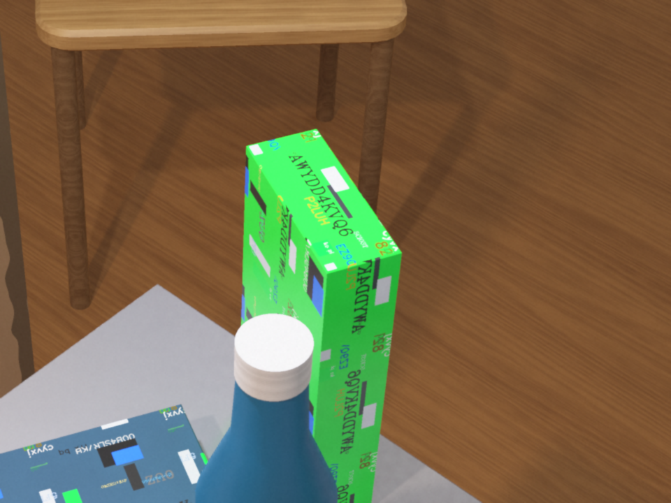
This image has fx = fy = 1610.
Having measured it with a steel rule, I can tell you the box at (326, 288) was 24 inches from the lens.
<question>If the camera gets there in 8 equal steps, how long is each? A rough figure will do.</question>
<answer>3 inches</answer>
